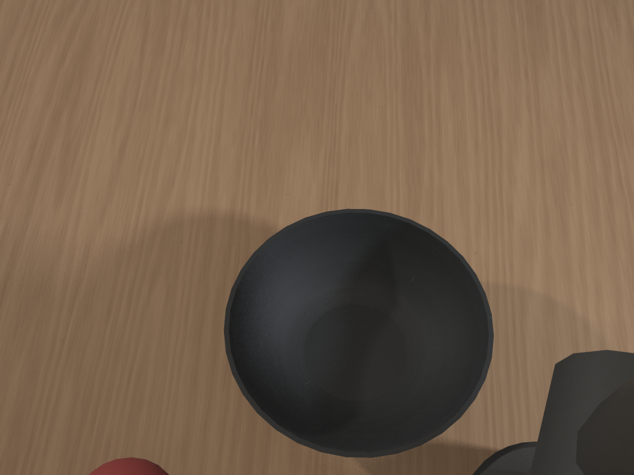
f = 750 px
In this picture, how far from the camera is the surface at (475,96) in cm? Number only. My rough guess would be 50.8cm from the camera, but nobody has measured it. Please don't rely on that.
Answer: 60.6
